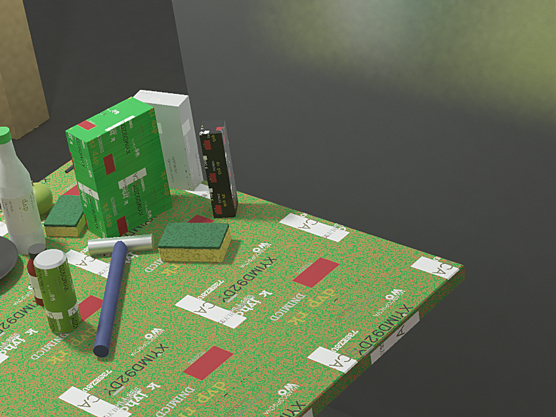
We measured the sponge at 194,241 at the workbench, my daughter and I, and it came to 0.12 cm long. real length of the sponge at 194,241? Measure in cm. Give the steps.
0.12 cm can't be right, so I'll go by the picture.
Distance ≈ 273.7 cm
Opposite edges: (159, 242), (230, 242)
Size in the image = 230 − 159 = 71 px
Focal length ≈ 1640 px
Actual size = distance × size in the image / focal length = 273.7 × 71 / 1640 = 11.8 cm
